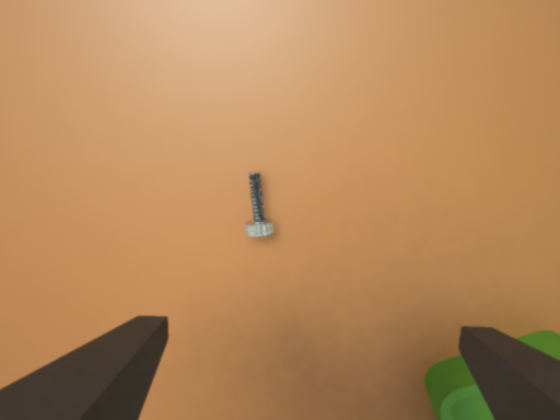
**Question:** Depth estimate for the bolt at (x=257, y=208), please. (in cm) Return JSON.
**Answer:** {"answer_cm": 20.5}

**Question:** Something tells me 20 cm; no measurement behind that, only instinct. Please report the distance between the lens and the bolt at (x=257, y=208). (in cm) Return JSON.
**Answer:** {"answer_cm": 20.5}

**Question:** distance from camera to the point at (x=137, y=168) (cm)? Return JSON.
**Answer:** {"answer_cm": 21.1}

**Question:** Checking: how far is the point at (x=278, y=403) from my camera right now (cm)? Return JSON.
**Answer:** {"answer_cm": 24.1}

